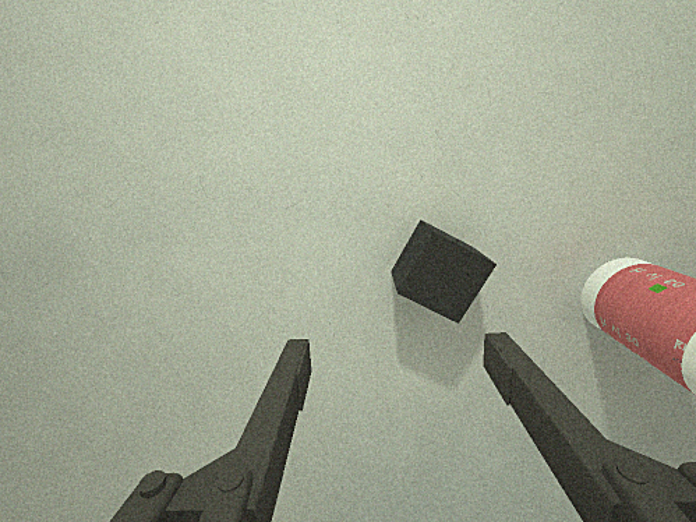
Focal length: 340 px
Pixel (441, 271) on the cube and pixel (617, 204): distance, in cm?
14 centimetres

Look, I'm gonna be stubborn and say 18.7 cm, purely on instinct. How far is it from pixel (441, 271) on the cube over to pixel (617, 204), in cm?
14 centimetres

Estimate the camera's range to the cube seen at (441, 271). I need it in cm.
20.2 centimetres

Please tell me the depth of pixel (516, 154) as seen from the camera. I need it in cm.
22.3 centimetres

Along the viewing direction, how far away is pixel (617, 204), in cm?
23 centimetres

